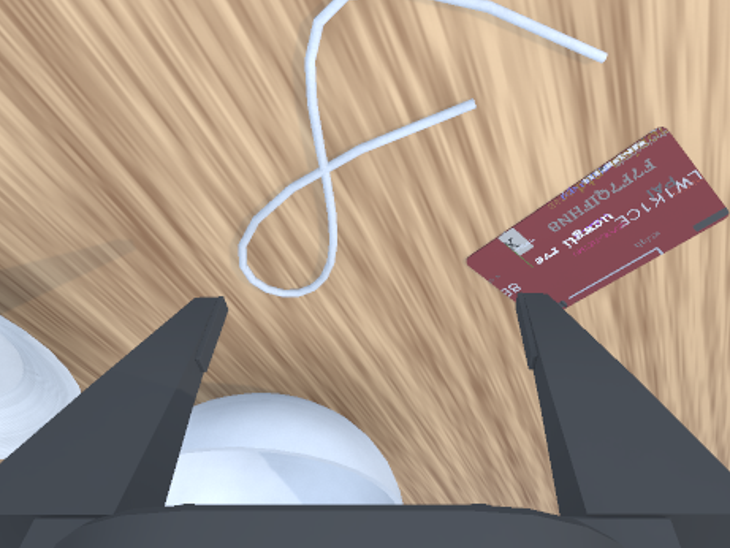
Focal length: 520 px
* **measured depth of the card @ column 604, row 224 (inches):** 7.4
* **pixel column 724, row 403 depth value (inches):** 10.8
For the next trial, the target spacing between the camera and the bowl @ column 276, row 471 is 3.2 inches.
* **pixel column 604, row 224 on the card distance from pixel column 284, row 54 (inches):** 5.1
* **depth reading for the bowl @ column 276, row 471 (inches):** 12.9
